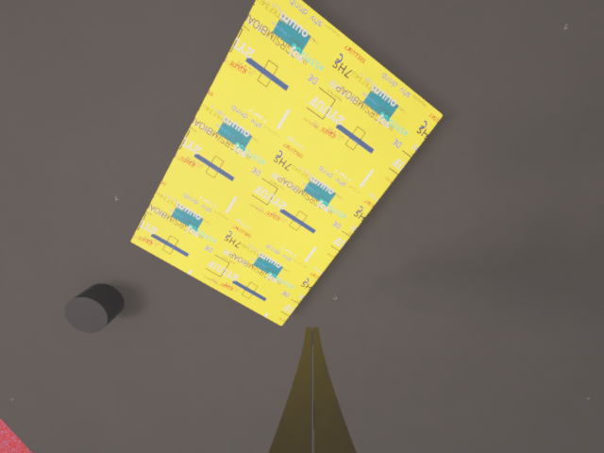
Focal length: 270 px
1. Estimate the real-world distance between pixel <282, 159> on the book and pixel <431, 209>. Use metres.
The distance is about 0.116 metres.
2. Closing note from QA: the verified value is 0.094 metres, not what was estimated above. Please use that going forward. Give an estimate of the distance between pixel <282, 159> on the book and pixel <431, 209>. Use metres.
0.094 metres
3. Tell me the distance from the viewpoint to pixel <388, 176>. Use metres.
The camera is 0.144 metres from pixel <388, 176>.
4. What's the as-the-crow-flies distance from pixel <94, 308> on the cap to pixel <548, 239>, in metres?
0.281 metres
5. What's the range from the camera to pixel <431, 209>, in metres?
The depth is 0.162 metres.
